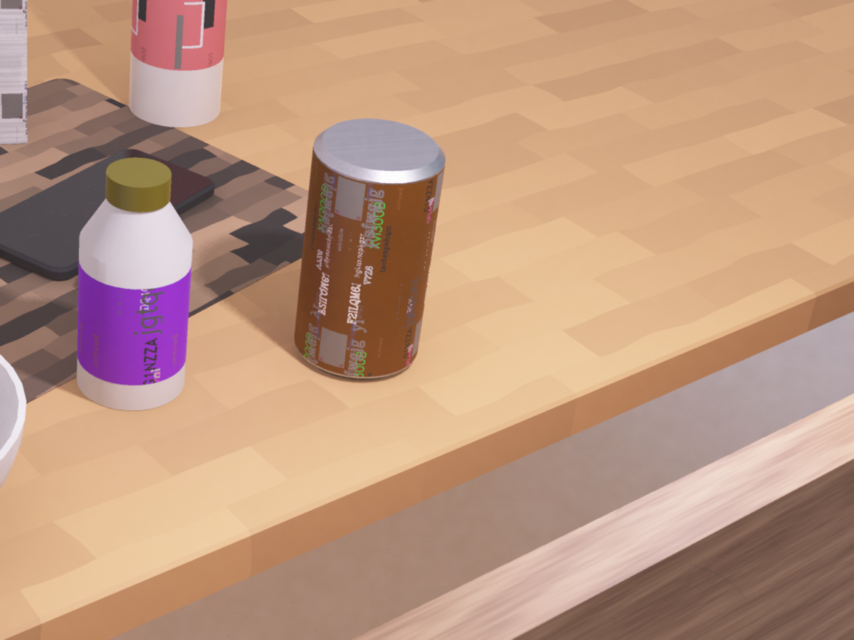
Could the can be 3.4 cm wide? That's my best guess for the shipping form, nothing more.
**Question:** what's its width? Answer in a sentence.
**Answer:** The span of the can from edge to edge is 6.4 cm.

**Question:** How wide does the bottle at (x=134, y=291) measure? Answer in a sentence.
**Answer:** The bottle at (x=134, y=291) has a width of 5.2 cm.

